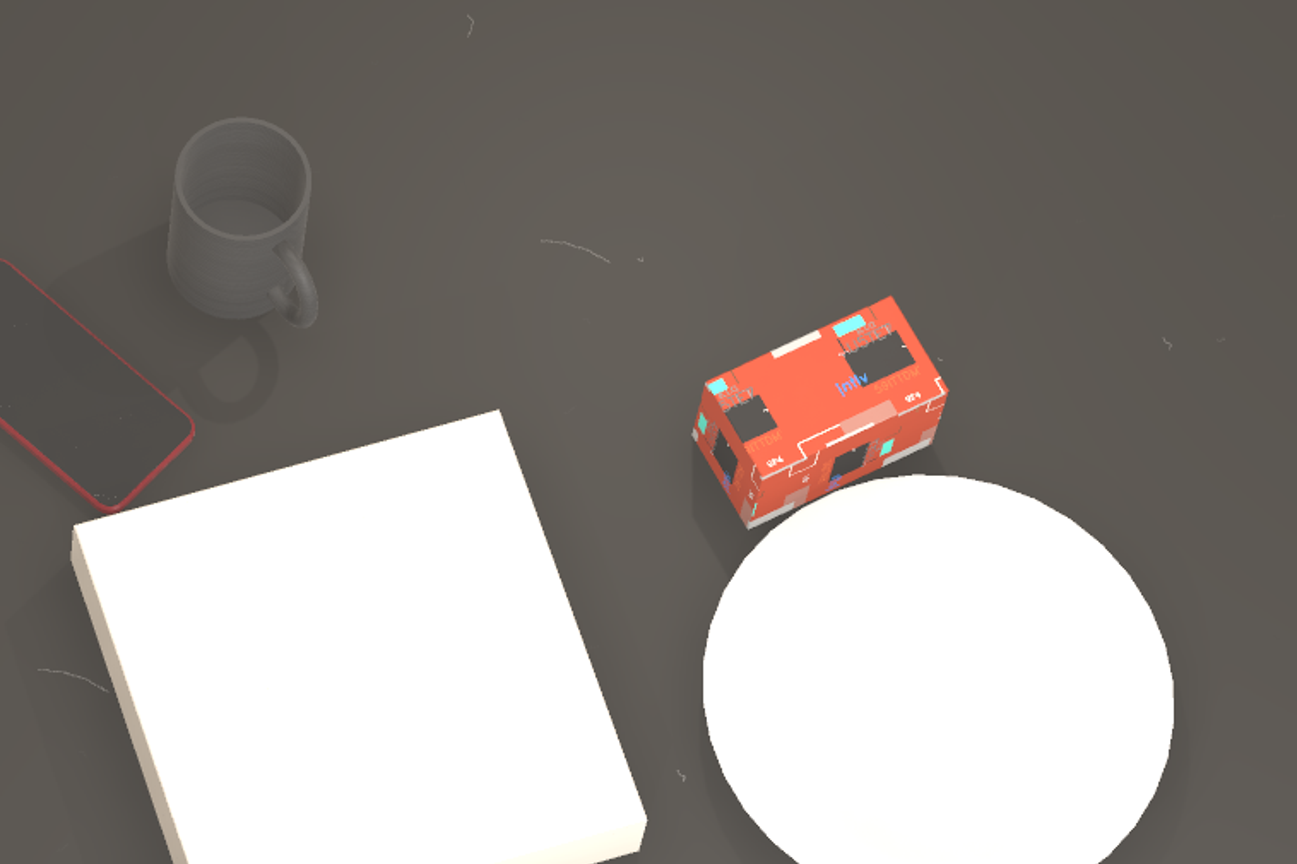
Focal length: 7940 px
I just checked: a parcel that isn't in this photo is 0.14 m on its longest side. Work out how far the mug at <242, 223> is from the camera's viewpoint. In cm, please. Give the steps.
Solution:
Real size ≈ 11.7 cm
Opposite edges: (242, 118), (242, 317)
Apparent size = 317 - 118 = 199 px
Depth = focal length × real size / apparent size = 7940 × 11.7 / 199 = 466.8 cm
